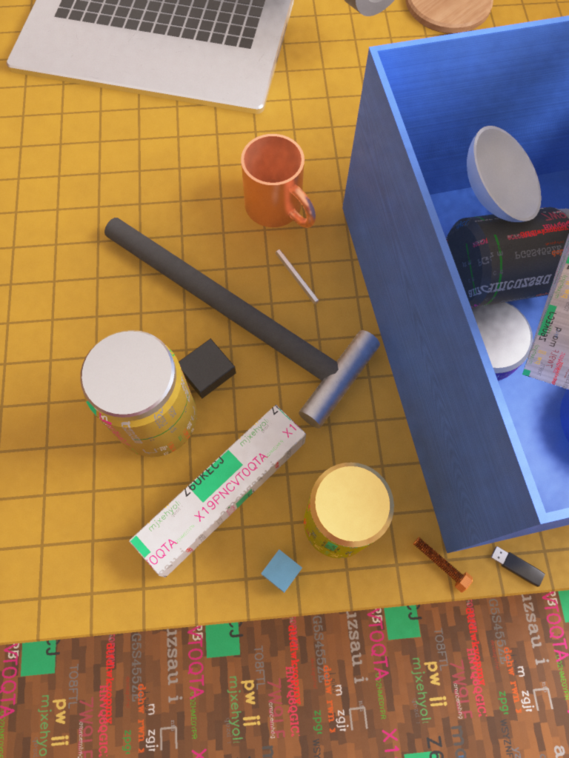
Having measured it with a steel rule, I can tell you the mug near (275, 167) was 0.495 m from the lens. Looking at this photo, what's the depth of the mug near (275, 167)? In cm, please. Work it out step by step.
Distance = 49.5 cm (given)
No estimate is needed, so the answer is 49.5 cm.
